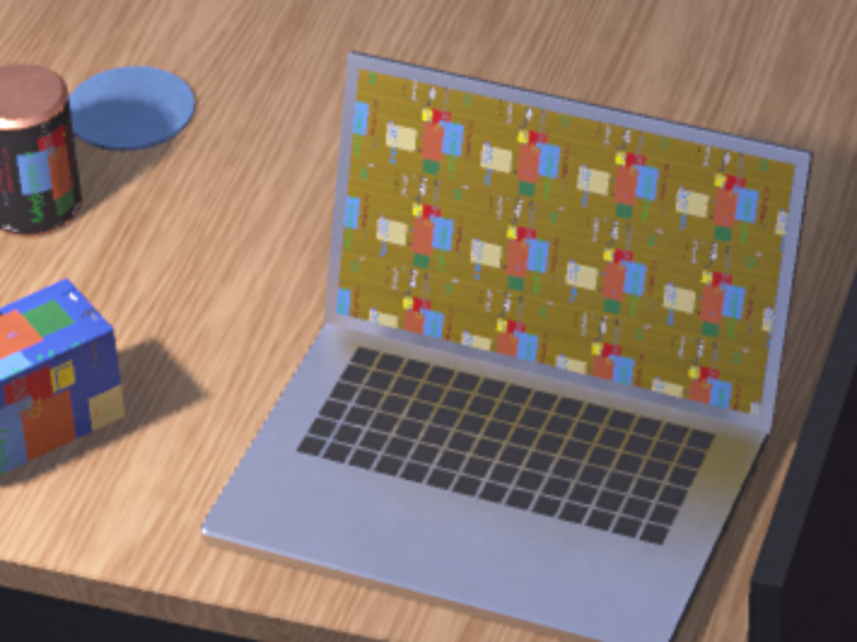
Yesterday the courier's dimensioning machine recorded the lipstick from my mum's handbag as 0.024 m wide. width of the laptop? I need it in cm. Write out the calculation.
Distance ≈ 255.6 cm
Edge pixels: (326, 298), (774, 418)
Size in pixels = √((774 - 326)² + (418 - 298)²) = 464 px
Focal length ≈ 3690 px
True size = distance × size in pixels / focal length = 255.6 × 464 / 3690 = 32.1 cm
